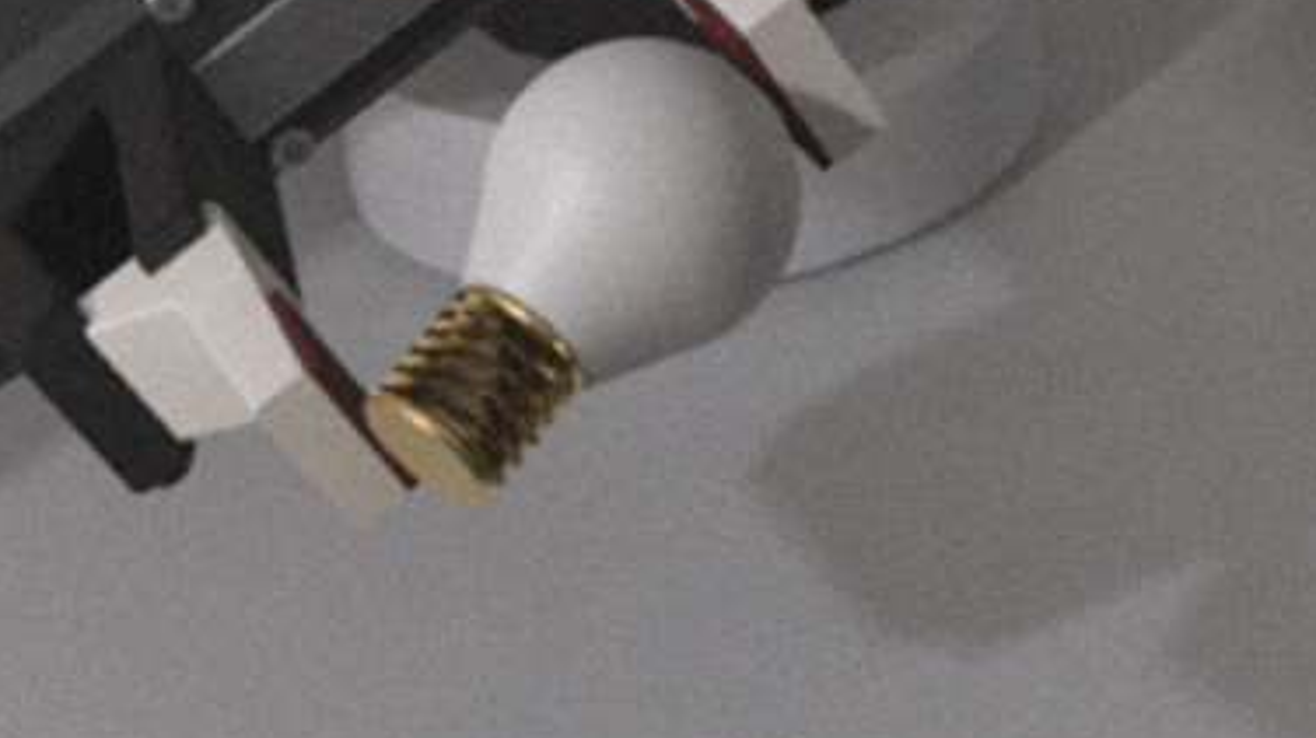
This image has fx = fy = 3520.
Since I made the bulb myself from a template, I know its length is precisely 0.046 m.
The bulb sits 0.331 m from the camera.
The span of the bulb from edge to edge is 0.025 m.
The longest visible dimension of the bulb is 0.046 m.
